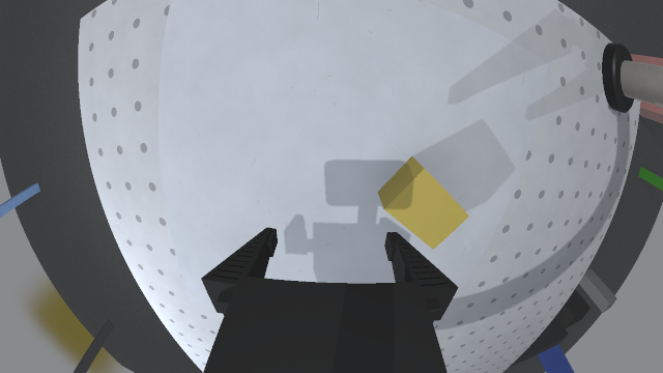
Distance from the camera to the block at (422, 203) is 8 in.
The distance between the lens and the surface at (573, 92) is 7 in.
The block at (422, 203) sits 8 in from the camera.
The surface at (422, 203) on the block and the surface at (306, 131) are 5 in apart.
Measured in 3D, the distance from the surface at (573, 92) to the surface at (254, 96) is 15 in.
